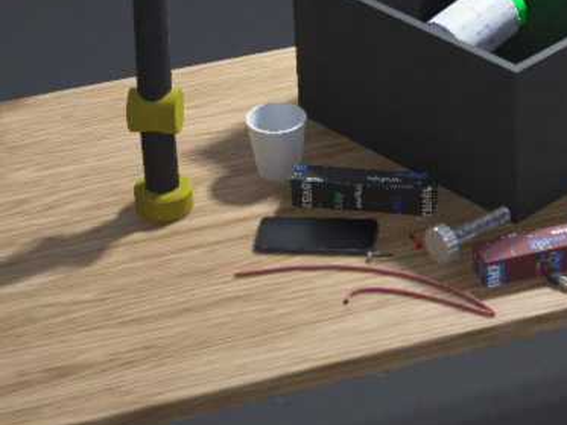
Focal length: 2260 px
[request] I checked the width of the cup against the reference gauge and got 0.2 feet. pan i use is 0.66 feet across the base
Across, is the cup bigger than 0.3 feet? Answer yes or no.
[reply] No
